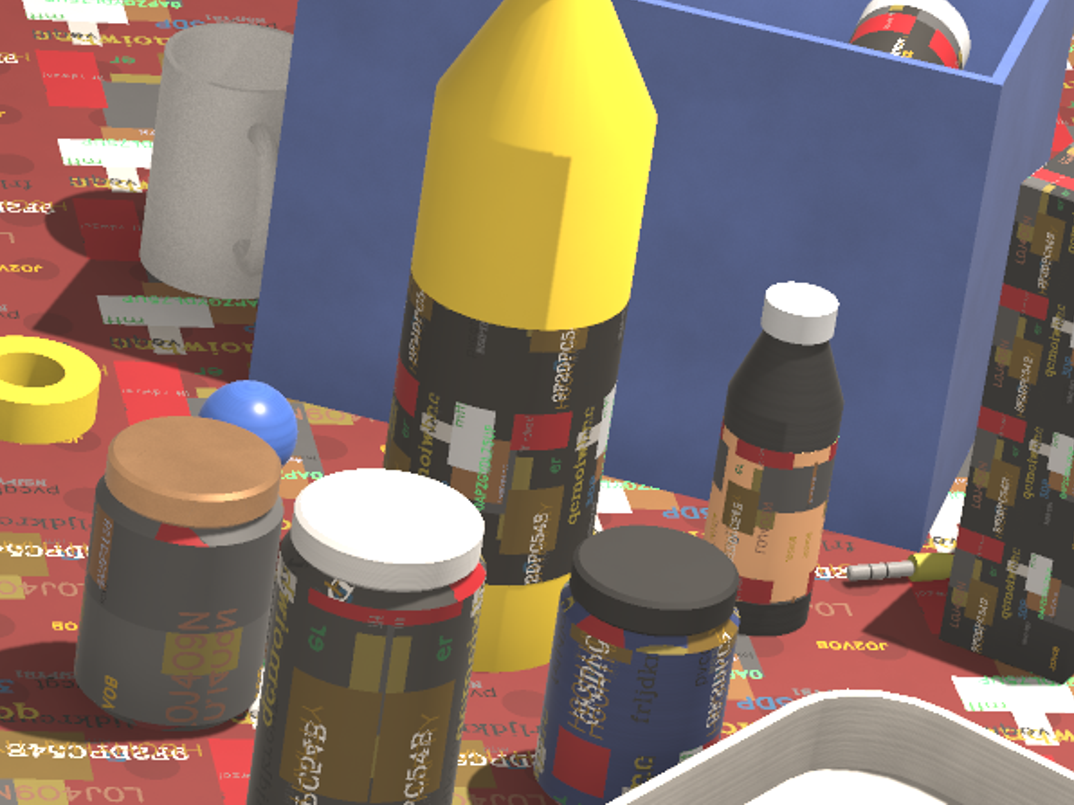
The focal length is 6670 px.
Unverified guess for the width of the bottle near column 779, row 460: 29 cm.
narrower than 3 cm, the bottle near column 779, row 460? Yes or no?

No.

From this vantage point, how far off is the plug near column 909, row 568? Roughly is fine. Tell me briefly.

Roughly 280 cm from the viewpoint.

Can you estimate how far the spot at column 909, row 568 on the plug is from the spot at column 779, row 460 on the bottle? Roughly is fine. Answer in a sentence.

It's about 12 cm.

